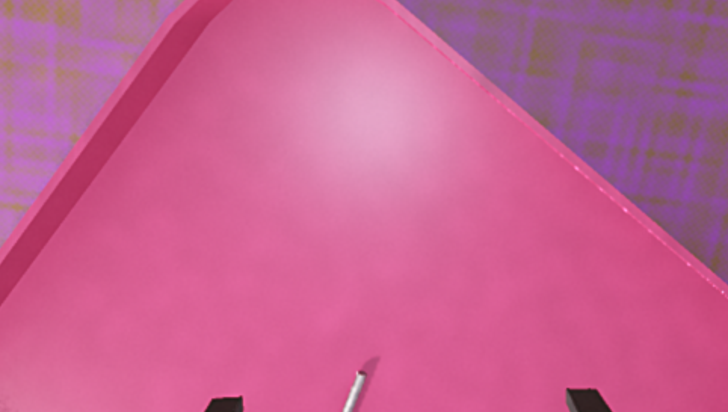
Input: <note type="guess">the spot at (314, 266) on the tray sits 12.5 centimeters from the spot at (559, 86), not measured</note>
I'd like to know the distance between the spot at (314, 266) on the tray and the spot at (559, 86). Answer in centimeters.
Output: around 10 centimeters
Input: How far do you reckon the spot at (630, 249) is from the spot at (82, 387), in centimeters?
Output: around 19.7 centimeters
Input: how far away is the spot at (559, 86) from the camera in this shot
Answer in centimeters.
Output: around 21.3 centimeters
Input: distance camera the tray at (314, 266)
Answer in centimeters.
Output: around 22.9 centimeters
